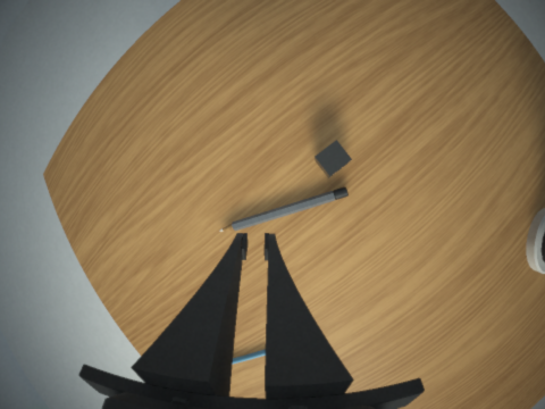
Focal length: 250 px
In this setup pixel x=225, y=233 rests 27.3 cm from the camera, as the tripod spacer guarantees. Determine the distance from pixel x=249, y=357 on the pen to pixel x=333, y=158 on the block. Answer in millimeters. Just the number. 251
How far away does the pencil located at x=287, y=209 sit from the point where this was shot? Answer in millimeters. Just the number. 249
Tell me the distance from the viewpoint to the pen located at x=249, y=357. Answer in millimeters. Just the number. 269
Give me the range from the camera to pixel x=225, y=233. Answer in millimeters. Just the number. 273
